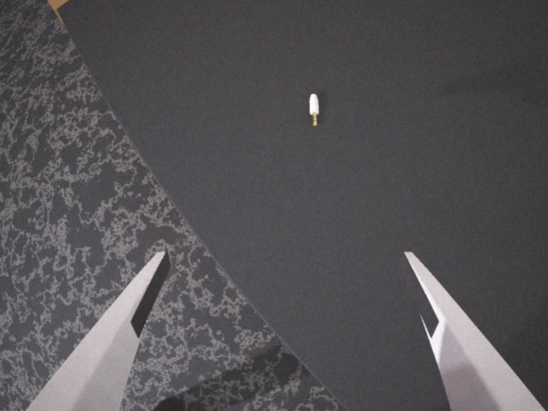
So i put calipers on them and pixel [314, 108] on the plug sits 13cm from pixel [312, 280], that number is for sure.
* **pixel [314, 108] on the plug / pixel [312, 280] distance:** 13cm
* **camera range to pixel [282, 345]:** 70.5cm
